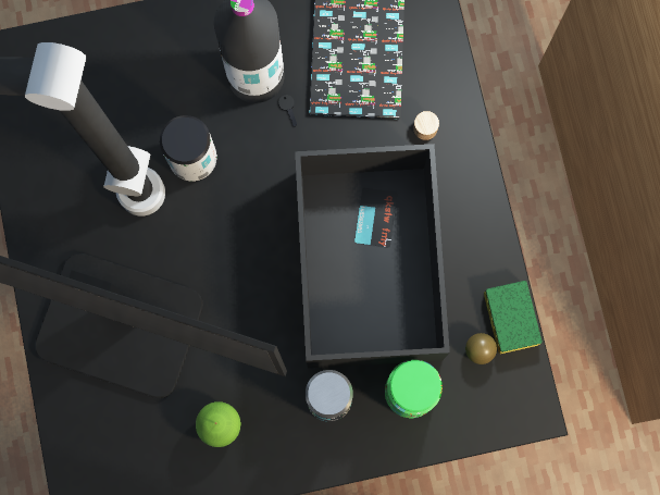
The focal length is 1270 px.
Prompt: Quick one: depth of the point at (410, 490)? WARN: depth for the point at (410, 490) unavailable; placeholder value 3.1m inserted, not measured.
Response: 2.68m

